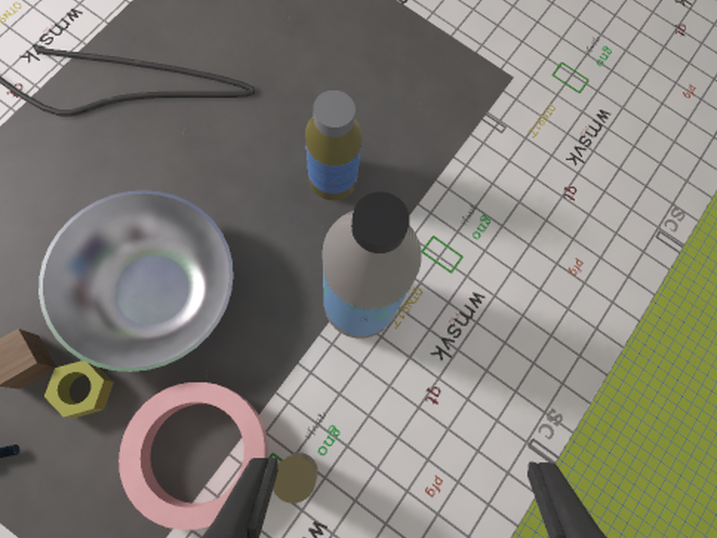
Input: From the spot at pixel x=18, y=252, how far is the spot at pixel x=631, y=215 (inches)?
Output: 21.4
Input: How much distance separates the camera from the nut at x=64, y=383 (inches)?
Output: 16.9
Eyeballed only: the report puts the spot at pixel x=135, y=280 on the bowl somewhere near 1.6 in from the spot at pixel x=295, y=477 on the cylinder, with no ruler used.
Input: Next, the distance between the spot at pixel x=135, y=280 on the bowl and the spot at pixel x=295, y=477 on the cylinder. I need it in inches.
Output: 8.6
